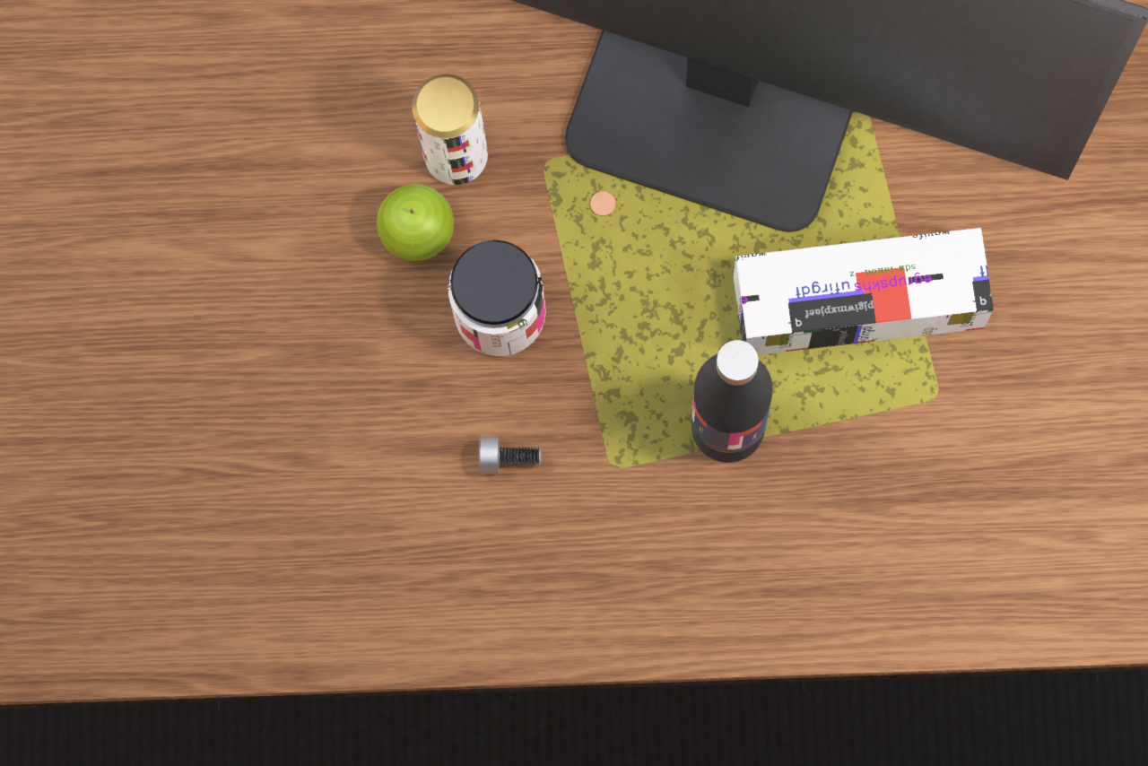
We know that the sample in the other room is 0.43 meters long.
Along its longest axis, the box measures 0.2 meters.
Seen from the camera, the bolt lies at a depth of 2.25 meters.
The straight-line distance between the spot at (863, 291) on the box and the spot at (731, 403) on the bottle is 0.19 meters.
